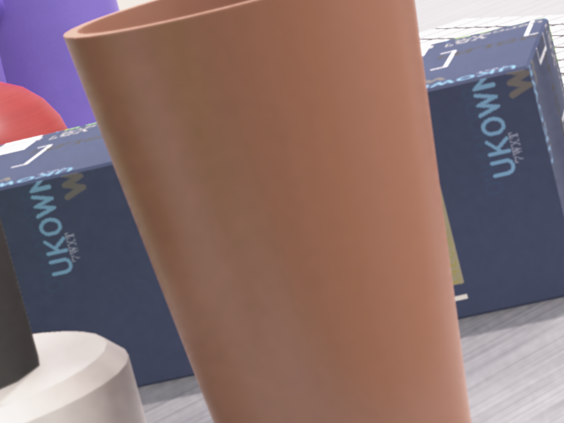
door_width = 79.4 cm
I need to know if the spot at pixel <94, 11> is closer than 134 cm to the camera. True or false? true
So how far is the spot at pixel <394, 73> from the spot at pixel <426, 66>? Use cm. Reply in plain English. My estimate is 17.3 cm.
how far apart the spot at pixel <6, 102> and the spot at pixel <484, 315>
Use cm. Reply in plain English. Around 32.2 cm, point to point.
